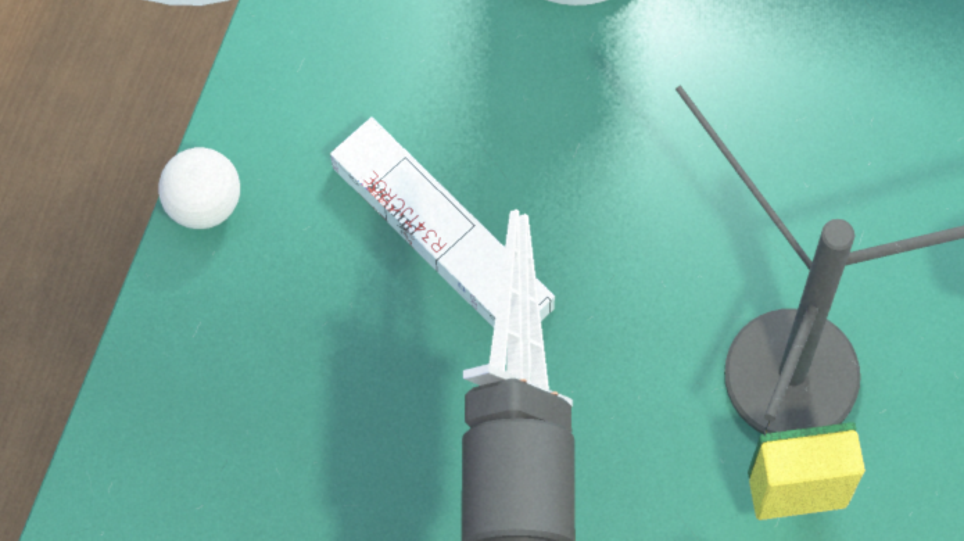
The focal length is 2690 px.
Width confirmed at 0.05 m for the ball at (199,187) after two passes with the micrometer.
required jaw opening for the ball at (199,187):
0.05 m
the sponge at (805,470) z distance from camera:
1.51 m
